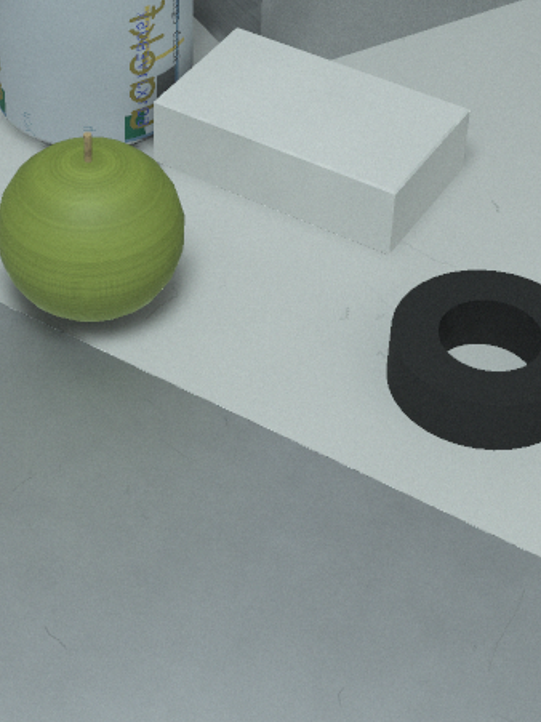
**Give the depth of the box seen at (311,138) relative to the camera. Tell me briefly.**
Measured from the camera, the box seen at (311,138) is 61.6cm away.

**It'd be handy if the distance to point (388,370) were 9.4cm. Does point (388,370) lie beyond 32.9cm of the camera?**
Yes.

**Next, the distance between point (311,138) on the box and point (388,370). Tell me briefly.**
A string stretched from point (311,138) on the box to point (388,370) would measure 9.4cm.

